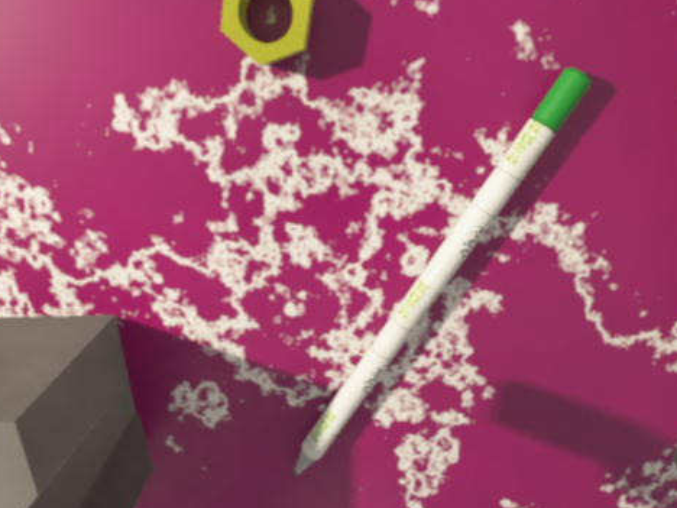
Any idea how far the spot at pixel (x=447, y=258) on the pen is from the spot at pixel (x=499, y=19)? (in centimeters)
6.1

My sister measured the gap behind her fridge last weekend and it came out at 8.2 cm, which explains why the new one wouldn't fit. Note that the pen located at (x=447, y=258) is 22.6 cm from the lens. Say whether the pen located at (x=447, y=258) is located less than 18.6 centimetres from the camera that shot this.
No

